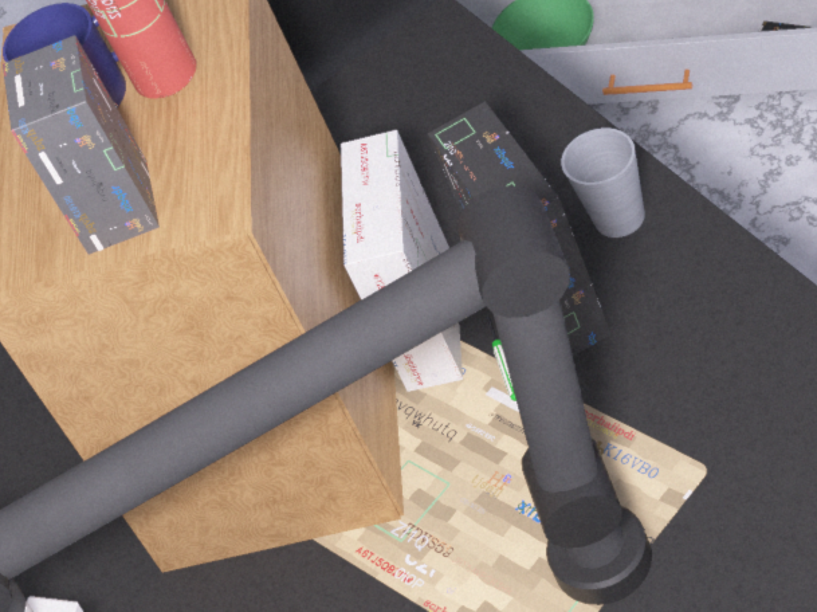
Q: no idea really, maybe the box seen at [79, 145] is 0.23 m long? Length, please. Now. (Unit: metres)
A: Somewhere around 0.18 m.
